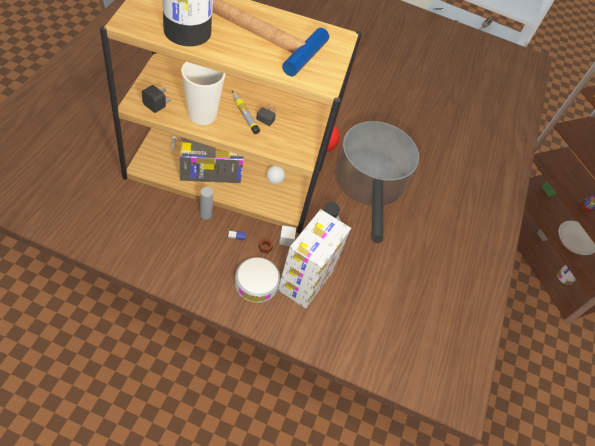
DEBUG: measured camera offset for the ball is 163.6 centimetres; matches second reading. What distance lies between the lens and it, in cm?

163.6 centimetres.

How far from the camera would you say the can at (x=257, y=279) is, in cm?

145.7 centimetres.

